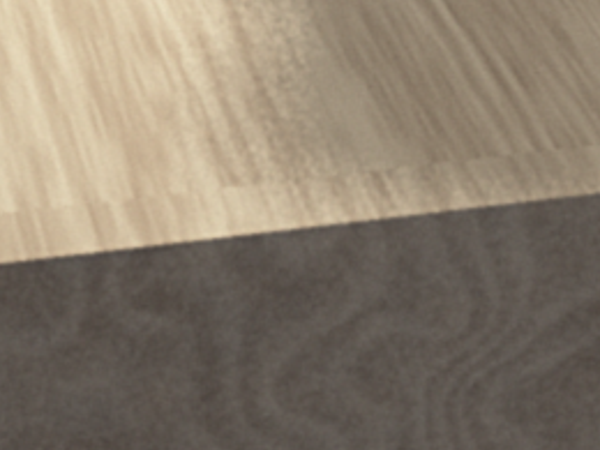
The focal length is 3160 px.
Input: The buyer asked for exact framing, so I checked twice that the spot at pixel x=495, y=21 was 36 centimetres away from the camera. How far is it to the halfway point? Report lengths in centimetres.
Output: 18 centimetres
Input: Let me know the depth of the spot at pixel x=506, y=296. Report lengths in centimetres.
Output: 32.3 centimetres
